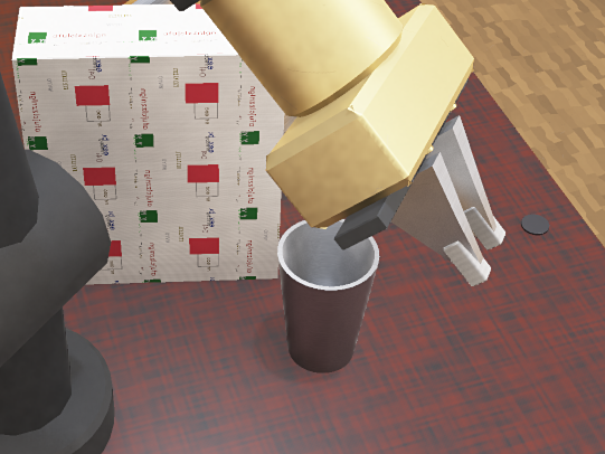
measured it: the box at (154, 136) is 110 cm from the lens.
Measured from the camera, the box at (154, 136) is 110 cm away.
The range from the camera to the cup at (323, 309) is 108 cm.
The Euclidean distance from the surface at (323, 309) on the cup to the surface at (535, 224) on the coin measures 33 cm.
